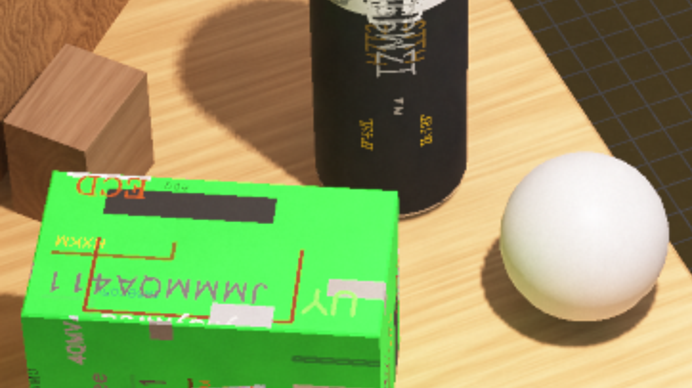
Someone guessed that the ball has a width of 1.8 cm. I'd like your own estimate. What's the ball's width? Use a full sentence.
The true width of the ball is 5.5 cm.
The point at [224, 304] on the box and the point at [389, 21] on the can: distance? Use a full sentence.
The point at [224, 304] on the box and the point at [389, 21] on the can are 11.5 cm apart.
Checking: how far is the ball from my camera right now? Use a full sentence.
Along the camera's viewing axis, the ball is 113.9 cm out.
